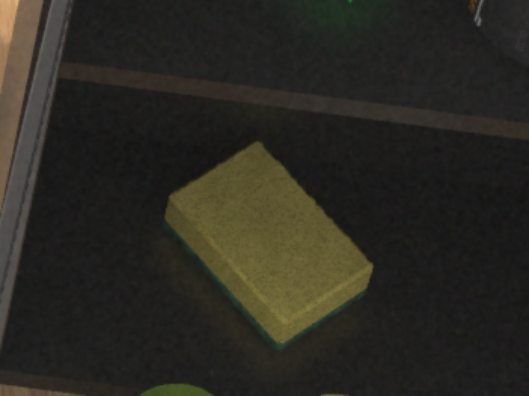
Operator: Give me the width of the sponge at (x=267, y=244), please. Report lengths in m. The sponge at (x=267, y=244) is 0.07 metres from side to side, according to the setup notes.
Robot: 0.07
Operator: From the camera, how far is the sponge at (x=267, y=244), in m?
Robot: 3.25
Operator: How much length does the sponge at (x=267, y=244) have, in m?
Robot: 0.1
